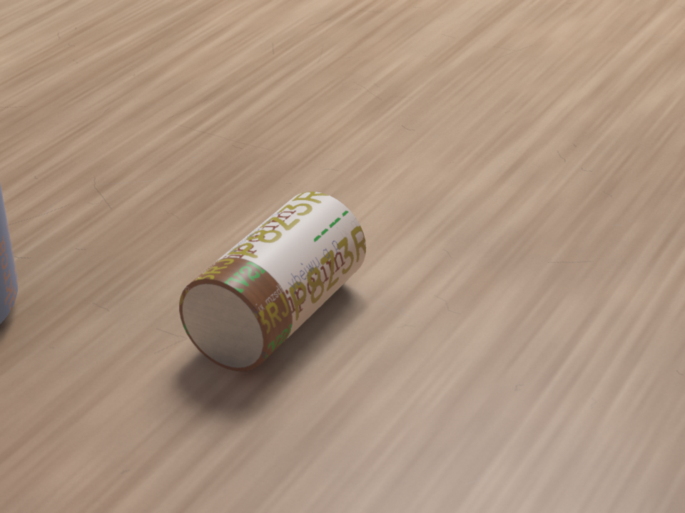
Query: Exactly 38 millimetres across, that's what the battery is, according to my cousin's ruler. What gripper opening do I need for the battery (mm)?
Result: 38
